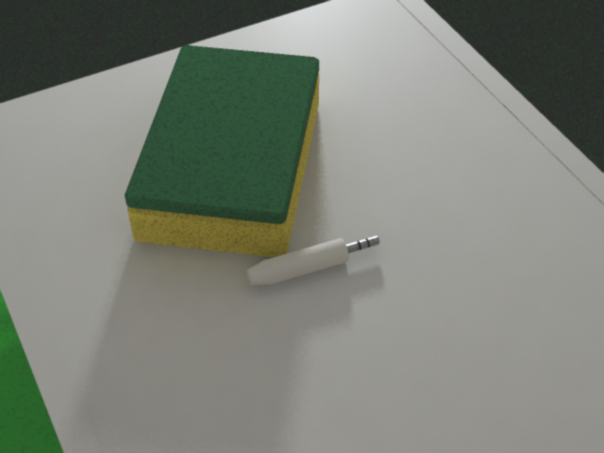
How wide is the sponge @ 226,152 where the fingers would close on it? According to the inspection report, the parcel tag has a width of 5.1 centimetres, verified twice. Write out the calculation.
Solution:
Depth ≈ 36.5 cm
Endpoints: (145, 140), (306, 158)
Apparent size = √((306 − 145)² + (158 − 140)²) = 162 px
Focal length ≈ 940 px
Real size = depth × apparent size ÷ focal length = 36.5 × 162 ÷ 940 = 6.3 cm
